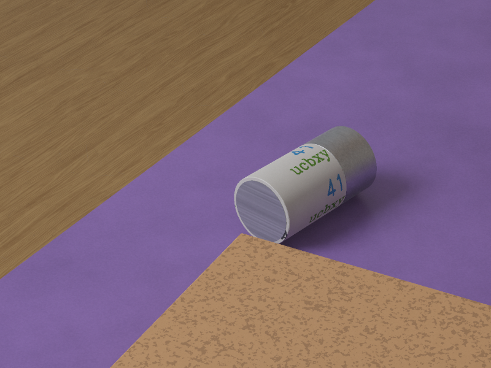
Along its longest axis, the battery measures 55 mm.
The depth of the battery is 435 mm.
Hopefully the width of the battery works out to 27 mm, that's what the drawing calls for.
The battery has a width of 25 mm.
